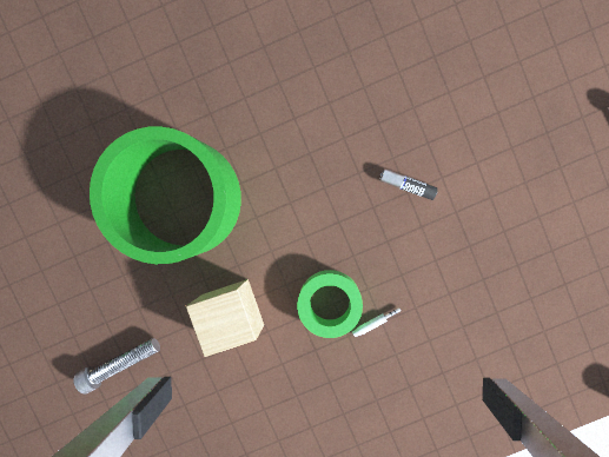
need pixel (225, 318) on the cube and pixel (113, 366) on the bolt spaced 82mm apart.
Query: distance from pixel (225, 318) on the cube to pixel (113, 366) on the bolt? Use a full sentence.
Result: Between pixel (225, 318) on the cube and pixel (113, 366) on the bolt, the distance is 108mm.
